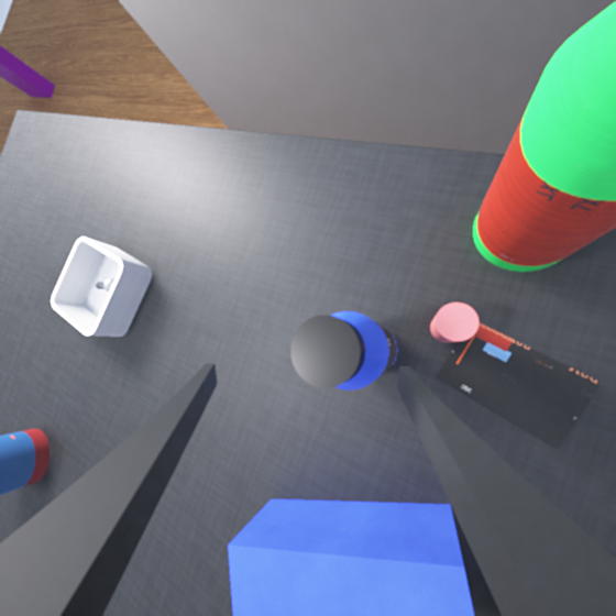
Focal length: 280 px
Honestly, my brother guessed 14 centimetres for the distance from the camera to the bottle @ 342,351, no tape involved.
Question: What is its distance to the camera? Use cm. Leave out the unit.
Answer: 11.4

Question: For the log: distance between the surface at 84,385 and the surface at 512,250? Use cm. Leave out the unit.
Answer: 48

